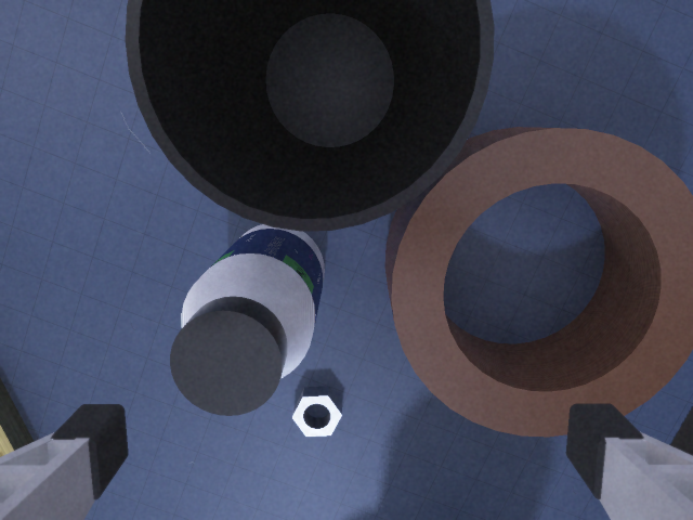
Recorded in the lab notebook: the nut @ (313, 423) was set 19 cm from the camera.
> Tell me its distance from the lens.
The nut @ (313, 423) sits 19 cm from the camera.
